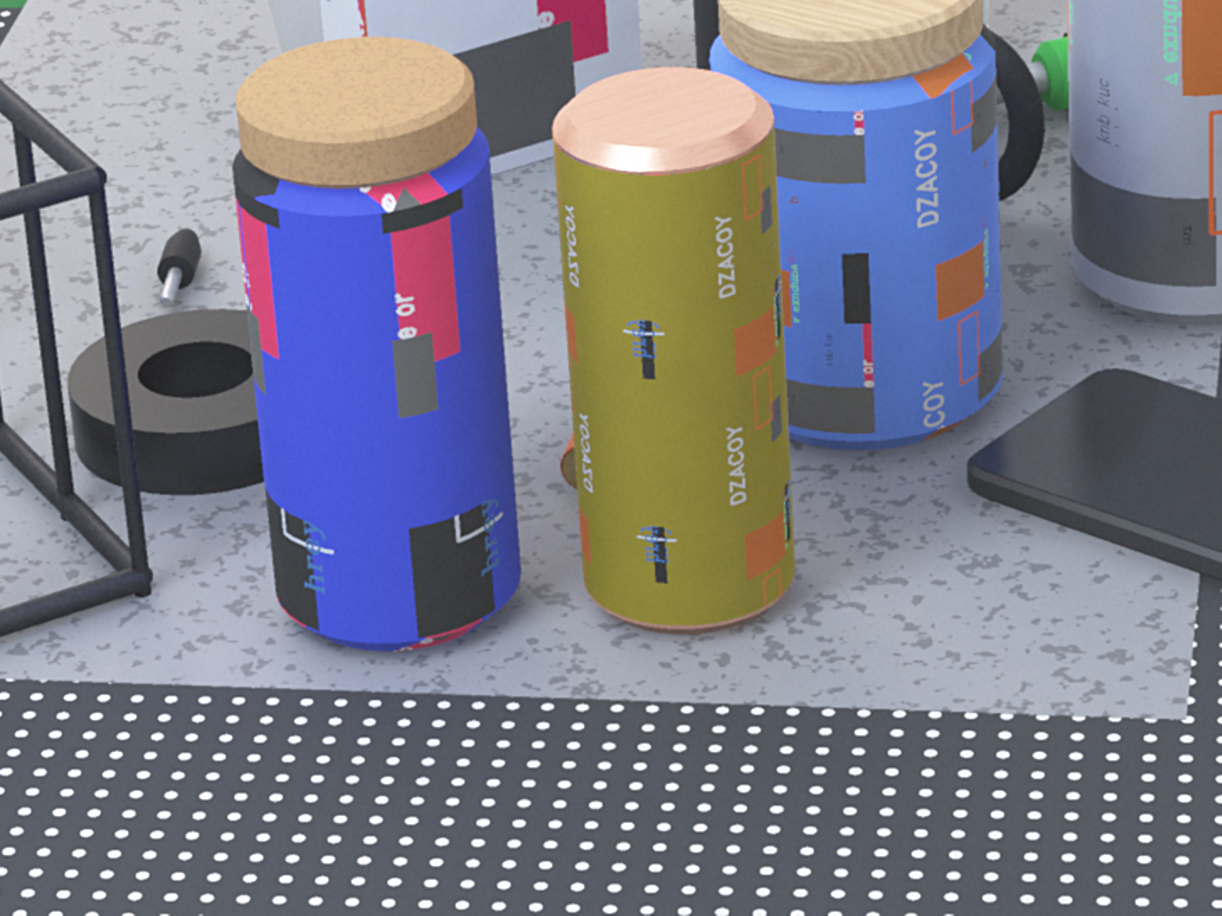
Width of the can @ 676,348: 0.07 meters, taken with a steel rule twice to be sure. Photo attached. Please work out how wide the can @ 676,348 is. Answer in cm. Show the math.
Physical size ≈ 7.0 cm, as given
Answer: 7.0 cm
